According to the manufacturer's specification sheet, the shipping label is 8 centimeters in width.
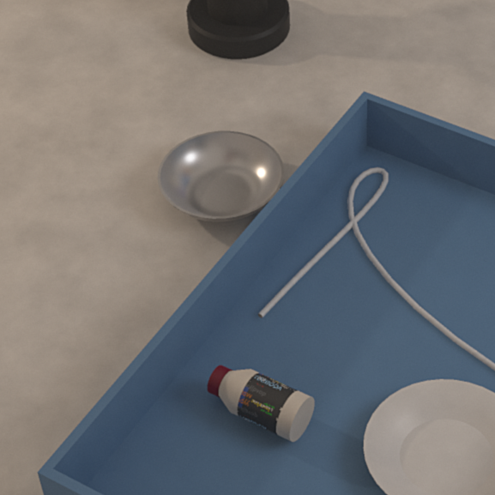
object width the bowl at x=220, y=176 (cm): 14
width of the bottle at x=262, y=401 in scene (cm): 5
